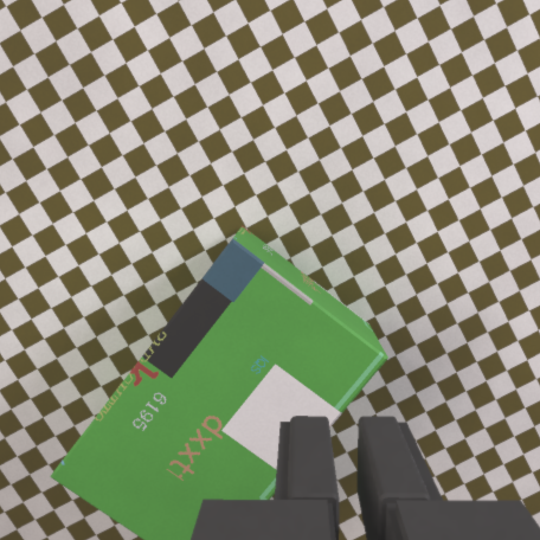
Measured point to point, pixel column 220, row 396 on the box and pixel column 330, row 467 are 7.6 cm apart.
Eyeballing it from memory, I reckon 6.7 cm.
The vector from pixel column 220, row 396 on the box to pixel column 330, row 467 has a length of 7.6 cm.
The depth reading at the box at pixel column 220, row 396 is 17.8 cm.
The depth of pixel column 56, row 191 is 21.4 cm.
